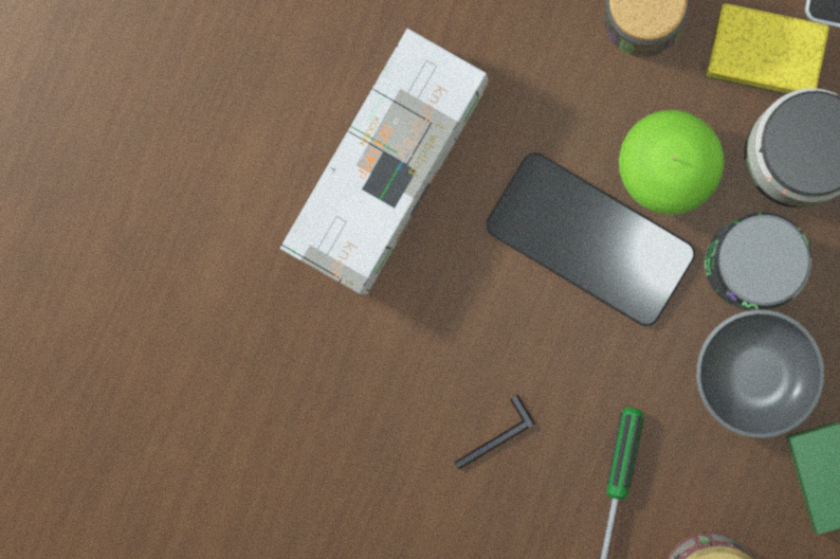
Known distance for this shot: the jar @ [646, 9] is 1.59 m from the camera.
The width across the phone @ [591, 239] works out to 0.08 m.
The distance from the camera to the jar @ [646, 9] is 1.59 m.
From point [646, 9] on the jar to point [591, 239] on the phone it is 0.2 m.
